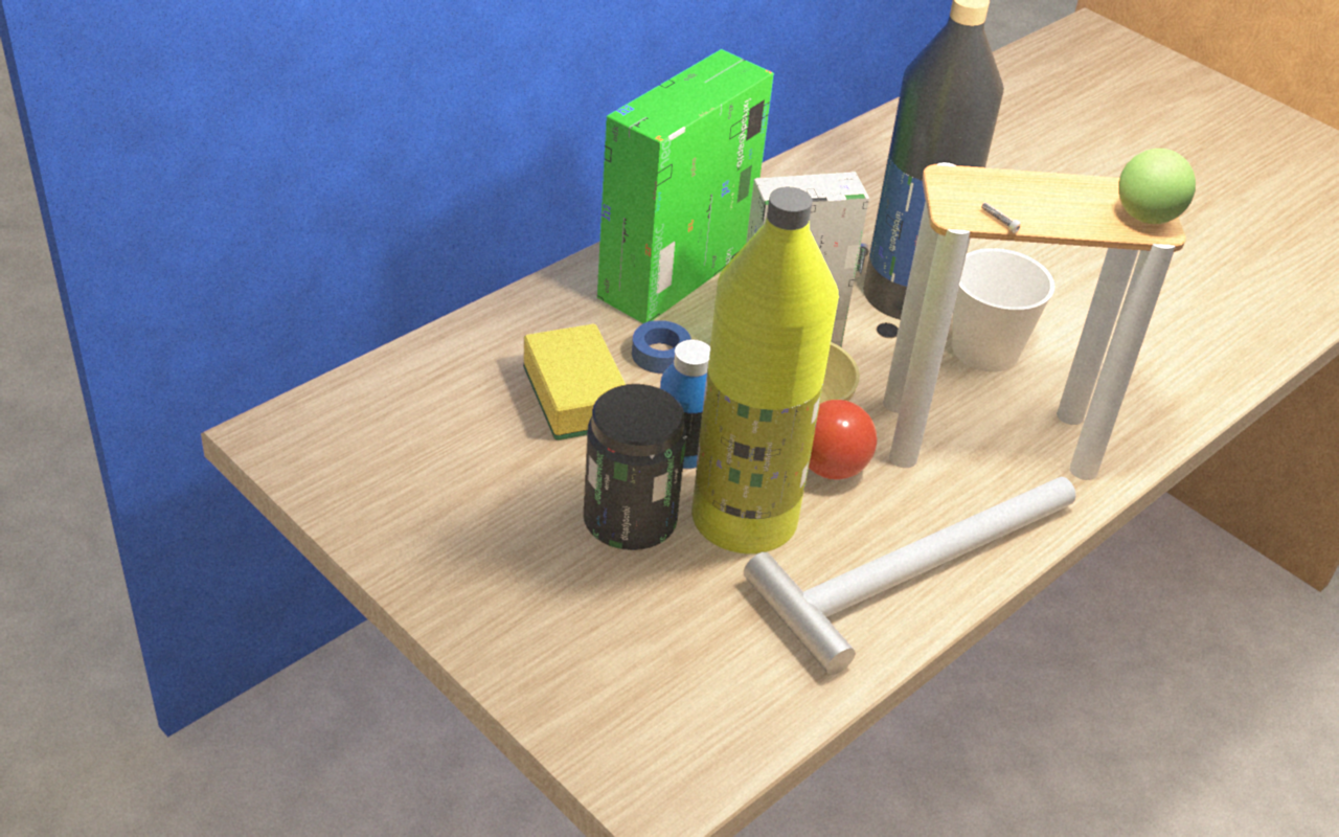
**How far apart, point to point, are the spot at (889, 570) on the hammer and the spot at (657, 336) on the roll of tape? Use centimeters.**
34

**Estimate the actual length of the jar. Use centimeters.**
13

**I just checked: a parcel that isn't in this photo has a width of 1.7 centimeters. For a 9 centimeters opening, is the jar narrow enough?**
Yes

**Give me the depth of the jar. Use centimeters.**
121

